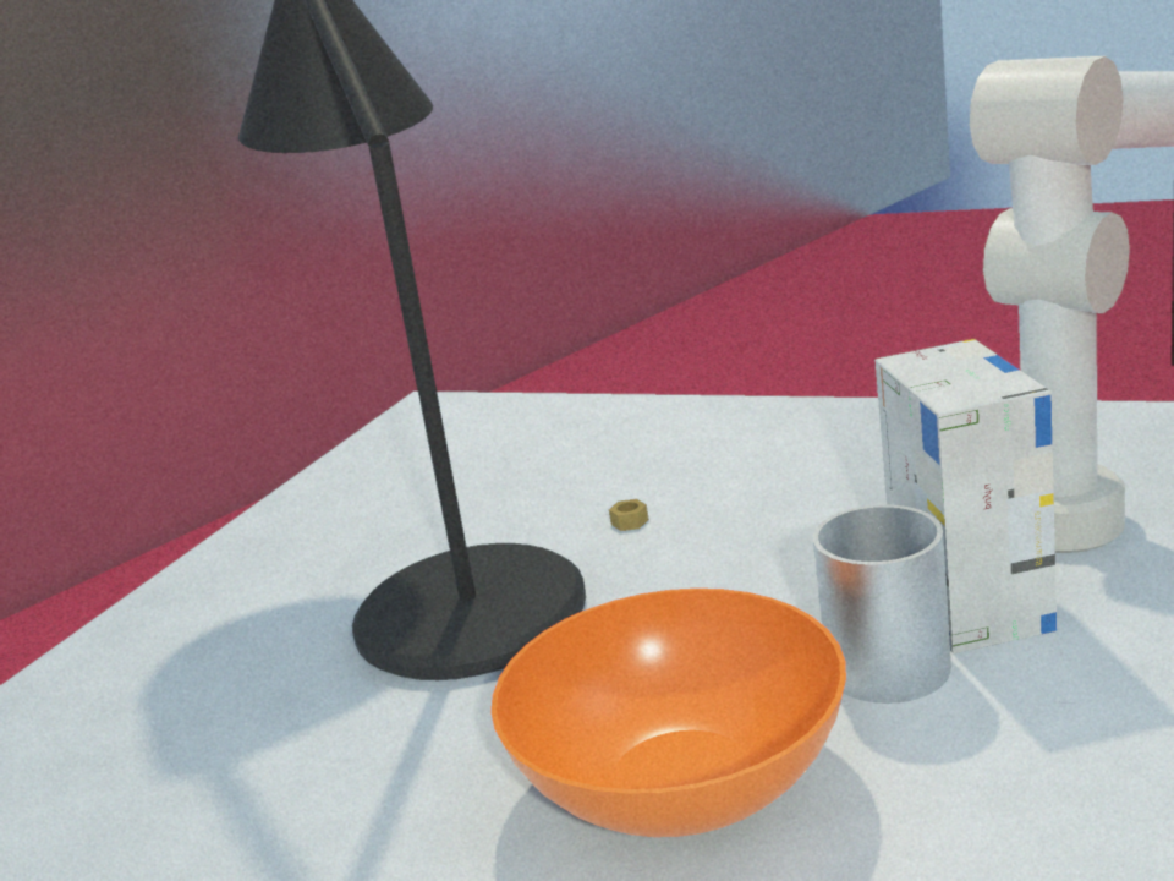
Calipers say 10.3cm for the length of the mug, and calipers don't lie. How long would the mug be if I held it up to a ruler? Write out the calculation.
Actual span = 10.3 cm (from the question)
So the length is 10.3 cm.
